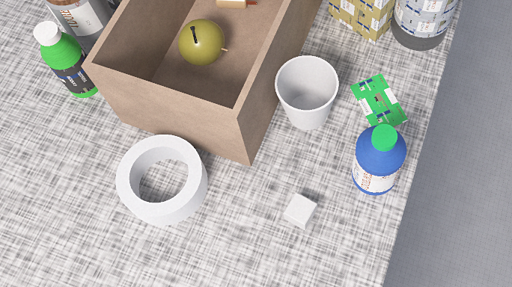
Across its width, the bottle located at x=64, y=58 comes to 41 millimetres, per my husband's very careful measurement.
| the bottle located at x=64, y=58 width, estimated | 41 millimetres |
